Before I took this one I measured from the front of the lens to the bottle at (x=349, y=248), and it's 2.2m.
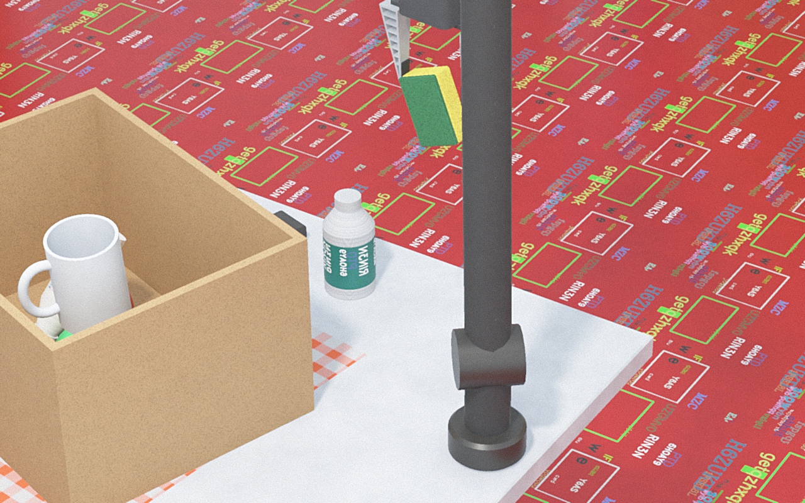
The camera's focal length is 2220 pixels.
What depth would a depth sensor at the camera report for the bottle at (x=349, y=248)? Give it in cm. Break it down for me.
Distance from the camera = 220.0 cm (from the question)
Answer: 220.0 cm
